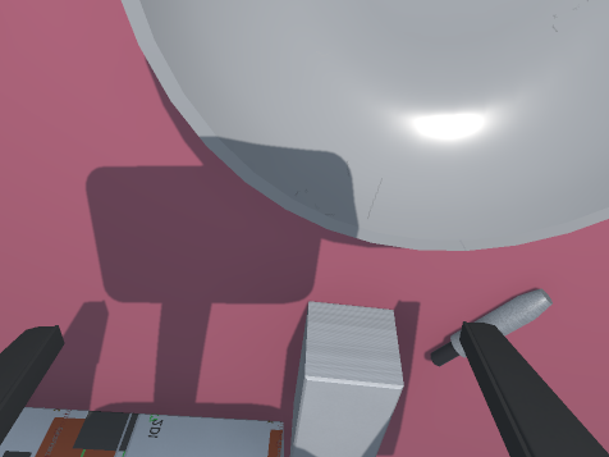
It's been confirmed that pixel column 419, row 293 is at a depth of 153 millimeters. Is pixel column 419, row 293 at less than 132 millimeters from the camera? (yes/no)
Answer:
no
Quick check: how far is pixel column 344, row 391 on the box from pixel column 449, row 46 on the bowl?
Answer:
95 millimeters
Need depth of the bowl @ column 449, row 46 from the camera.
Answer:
The camera is 102 millimeters from the bowl @ column 449, row 46.
